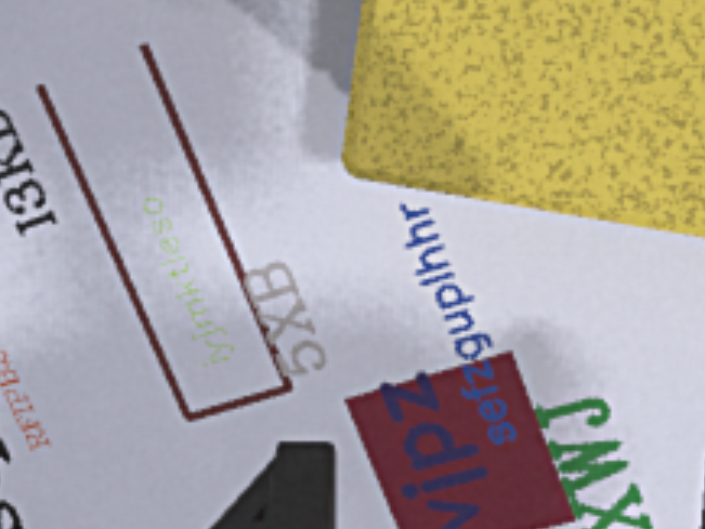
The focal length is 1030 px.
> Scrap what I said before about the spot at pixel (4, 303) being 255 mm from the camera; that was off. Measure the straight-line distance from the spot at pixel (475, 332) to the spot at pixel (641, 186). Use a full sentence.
A straight line from the spot at pixel (475, 332) to the spot at pixel (641, 186) would be 53 mm long.
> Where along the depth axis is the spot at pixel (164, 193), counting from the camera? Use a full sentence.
The distance from the camera to the spot at pixel (164, 193) is 171 mm.
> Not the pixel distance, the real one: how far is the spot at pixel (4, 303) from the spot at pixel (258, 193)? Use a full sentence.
A string stretched from the spot at pixel (4, 303) to the spot at pixel (258, 193) would measure 51 mm.
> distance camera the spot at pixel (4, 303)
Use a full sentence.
Relative to the camera, the spot at pixel (4, 303) sits at a depth of 183 mm.
